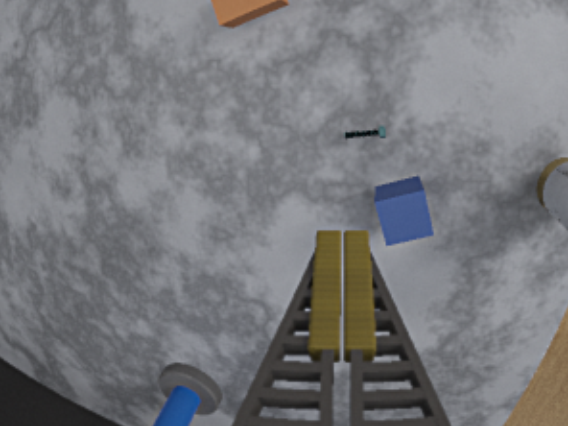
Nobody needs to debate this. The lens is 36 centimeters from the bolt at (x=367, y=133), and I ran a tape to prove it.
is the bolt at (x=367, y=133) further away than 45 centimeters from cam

no

